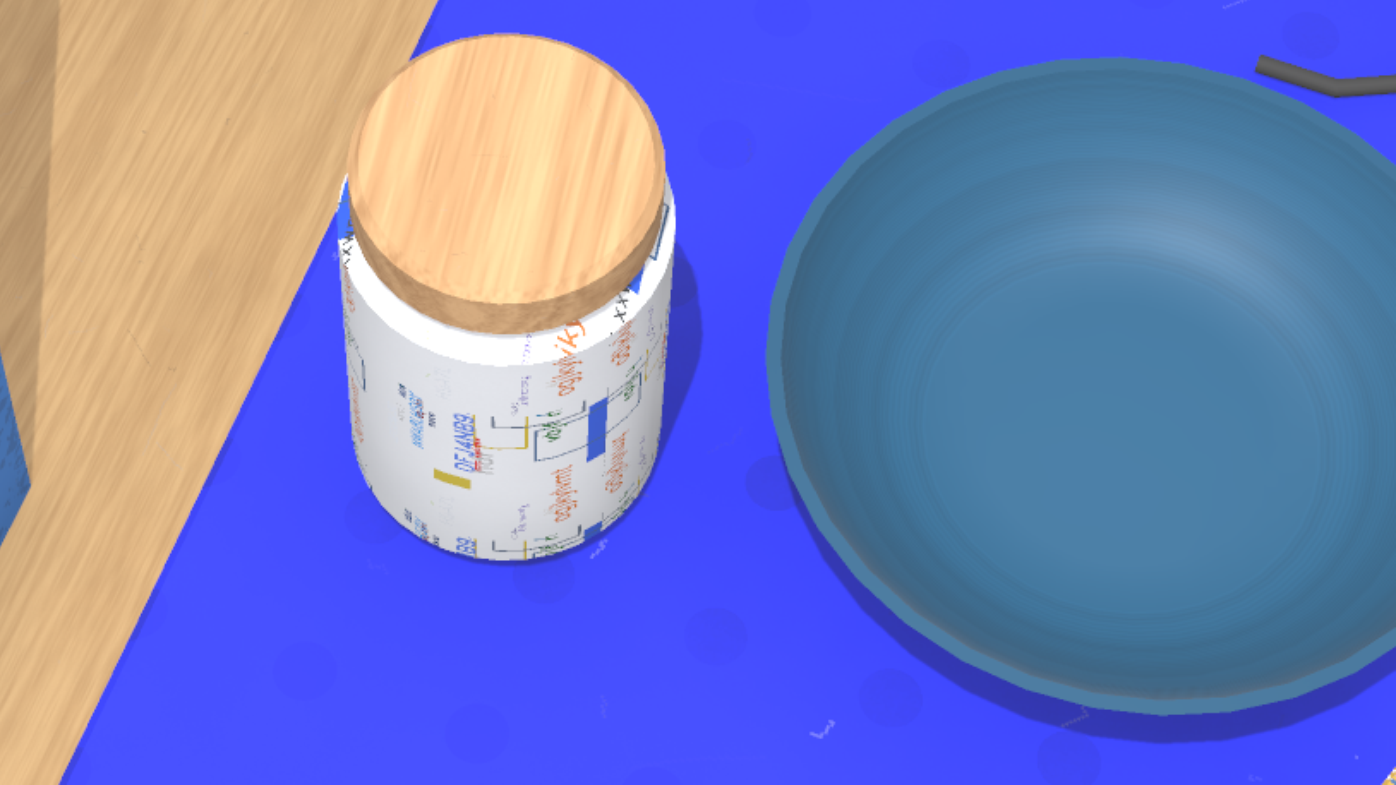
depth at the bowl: 77.3 centimeters
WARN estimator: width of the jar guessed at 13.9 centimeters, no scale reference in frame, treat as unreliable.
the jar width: 6 centimeters
